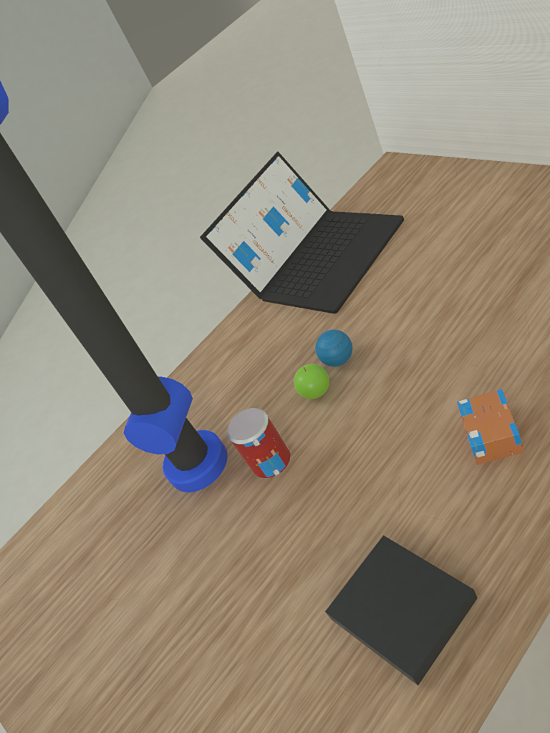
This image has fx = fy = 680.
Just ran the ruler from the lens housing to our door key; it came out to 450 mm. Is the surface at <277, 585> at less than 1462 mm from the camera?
yes
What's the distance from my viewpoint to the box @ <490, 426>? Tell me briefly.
Estimated at 1012 mm.
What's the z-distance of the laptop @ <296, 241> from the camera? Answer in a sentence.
It's about 1584 mm away.
